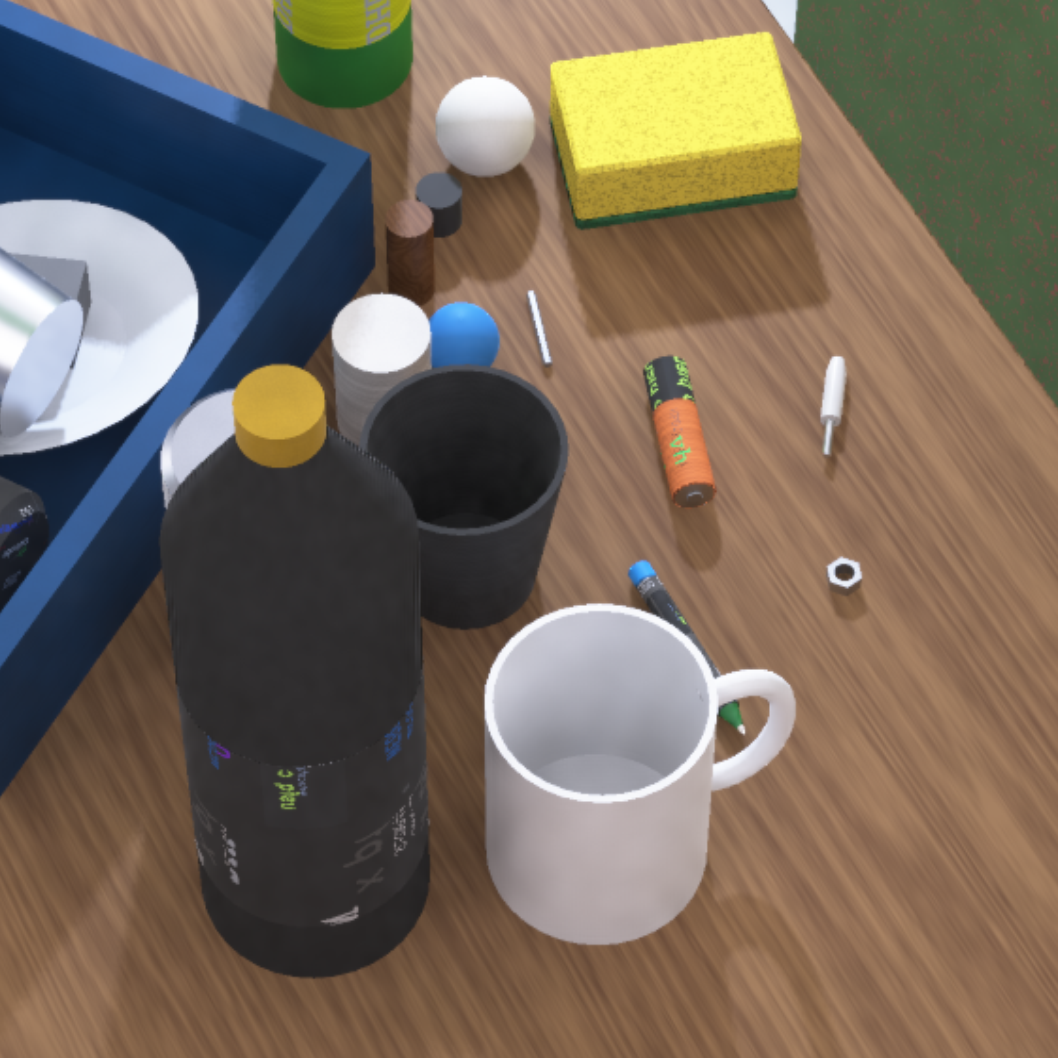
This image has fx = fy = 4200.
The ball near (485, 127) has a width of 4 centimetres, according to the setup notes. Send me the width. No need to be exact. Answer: 4 centimetres
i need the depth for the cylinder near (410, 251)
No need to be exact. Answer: 167 centimetres
